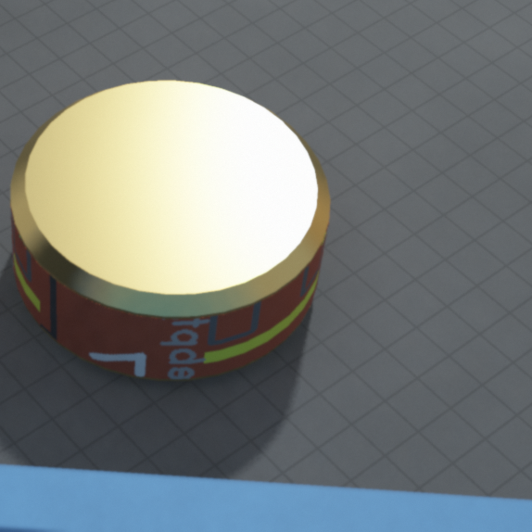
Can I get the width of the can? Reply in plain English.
That'd be about 8.2 cm.
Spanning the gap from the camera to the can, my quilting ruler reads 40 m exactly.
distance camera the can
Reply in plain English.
I think there's been a mix-up: it looks like 40.2 cm, not 40 m.
